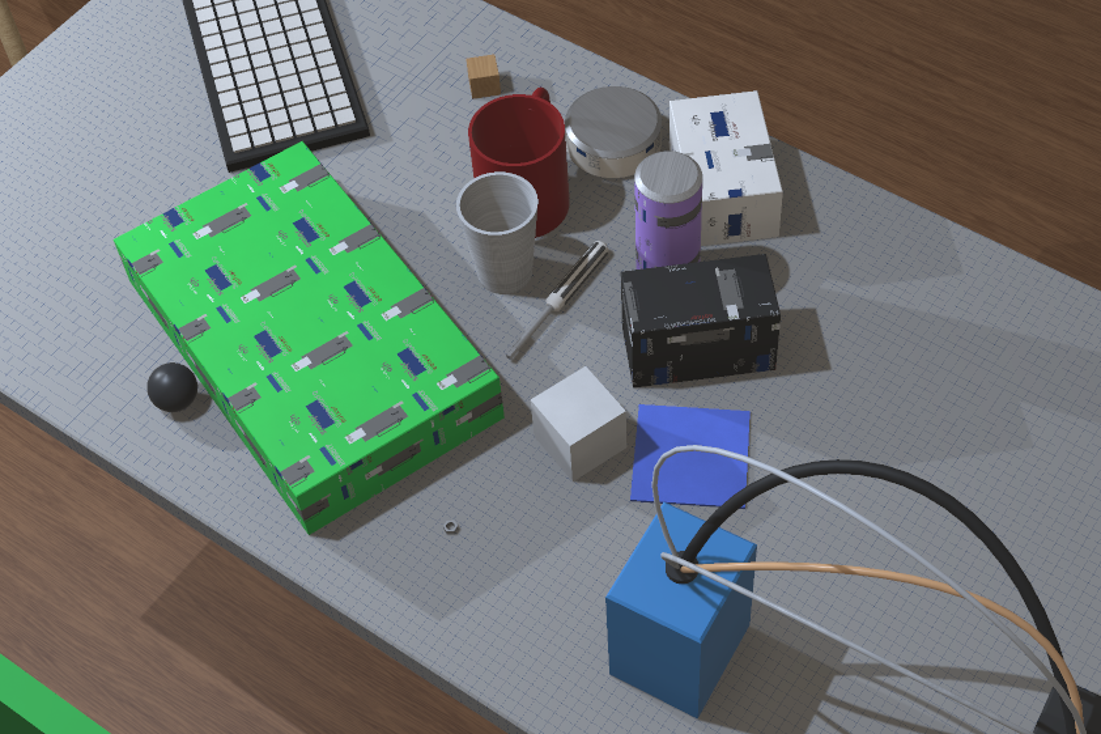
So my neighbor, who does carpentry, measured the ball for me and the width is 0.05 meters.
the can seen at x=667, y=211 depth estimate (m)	1.78
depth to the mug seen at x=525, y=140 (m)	1.99
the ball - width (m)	0.05
